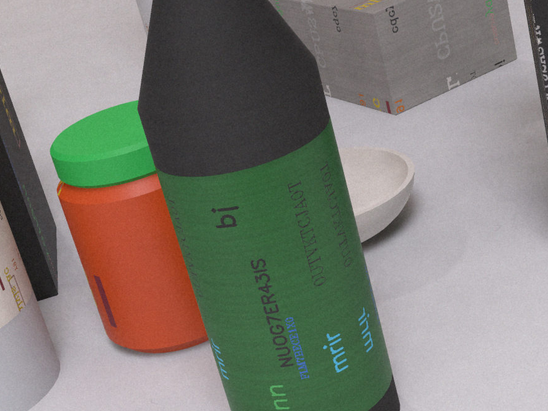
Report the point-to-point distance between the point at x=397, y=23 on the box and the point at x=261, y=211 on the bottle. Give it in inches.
13.6 in

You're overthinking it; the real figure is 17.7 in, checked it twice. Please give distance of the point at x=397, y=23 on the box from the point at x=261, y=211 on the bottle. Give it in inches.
17.7 in

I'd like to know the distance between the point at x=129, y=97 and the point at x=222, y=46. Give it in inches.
27.2 in

